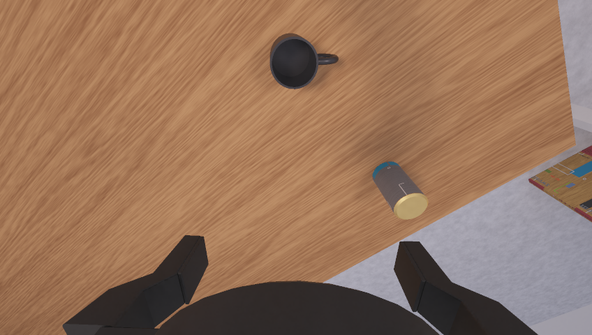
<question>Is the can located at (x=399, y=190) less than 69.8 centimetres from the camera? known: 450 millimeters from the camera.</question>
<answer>Yes.</answer>
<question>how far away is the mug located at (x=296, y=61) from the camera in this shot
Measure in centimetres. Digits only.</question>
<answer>40</answer>
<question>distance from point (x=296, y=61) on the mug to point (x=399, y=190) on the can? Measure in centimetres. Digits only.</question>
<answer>30.3</answer>
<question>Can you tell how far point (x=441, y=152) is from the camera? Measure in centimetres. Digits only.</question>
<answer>53.4</answer>
